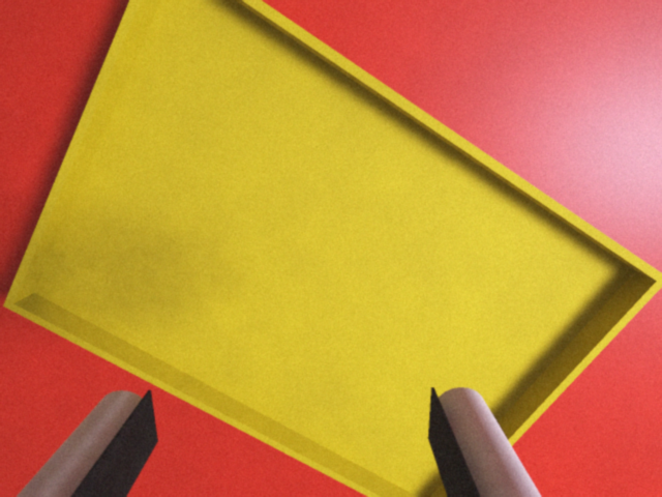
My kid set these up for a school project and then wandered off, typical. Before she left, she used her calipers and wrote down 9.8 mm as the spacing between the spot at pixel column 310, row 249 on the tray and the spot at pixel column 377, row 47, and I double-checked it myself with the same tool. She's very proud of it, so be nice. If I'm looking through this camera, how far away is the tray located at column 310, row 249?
20.5 centimetres
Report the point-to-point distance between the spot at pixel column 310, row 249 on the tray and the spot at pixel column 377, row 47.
That 9.8 mm doesn't fit this picture. I'd estimate 9.8 centimetres.
